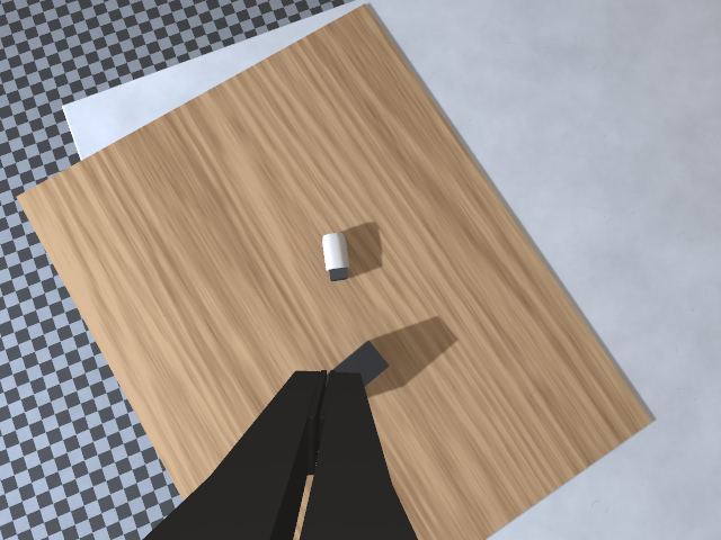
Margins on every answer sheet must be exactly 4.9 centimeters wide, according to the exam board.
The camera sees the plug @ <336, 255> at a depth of 45.8 centimeters.
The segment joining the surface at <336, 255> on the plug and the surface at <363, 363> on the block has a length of 10.5 centimeters.
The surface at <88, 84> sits 149.8 centimeters from the camera.
